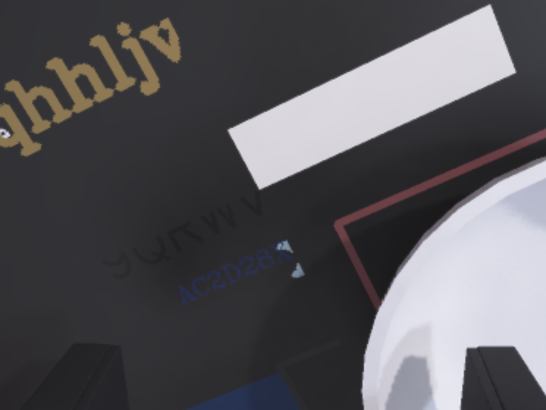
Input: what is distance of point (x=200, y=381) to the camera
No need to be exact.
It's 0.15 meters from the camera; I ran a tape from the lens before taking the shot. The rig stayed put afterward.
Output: 0.15 meters.
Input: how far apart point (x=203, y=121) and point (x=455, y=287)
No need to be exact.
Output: 0.07 meters.
